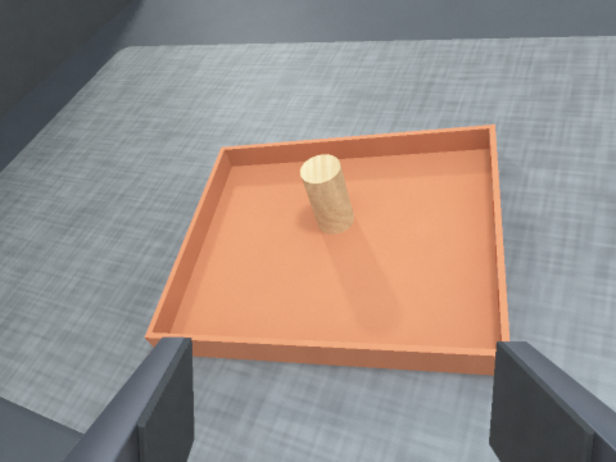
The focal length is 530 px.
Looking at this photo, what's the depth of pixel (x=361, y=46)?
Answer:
549 millimeters
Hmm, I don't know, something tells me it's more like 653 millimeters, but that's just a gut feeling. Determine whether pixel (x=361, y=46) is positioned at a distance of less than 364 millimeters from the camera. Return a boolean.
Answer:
false
